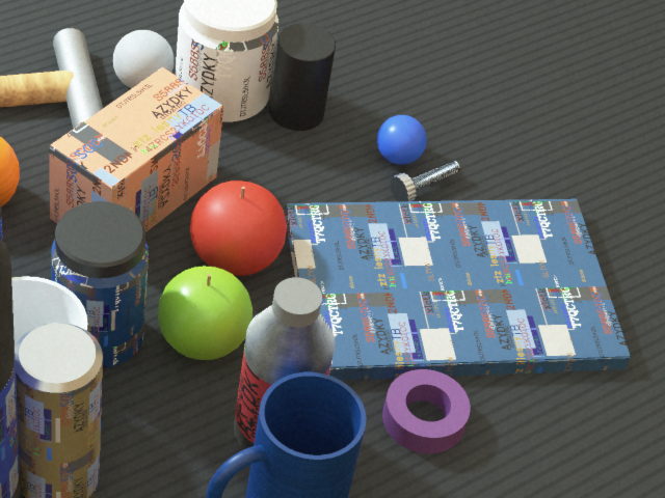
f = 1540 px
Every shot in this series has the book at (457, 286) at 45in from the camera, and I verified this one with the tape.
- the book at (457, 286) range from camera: 45in
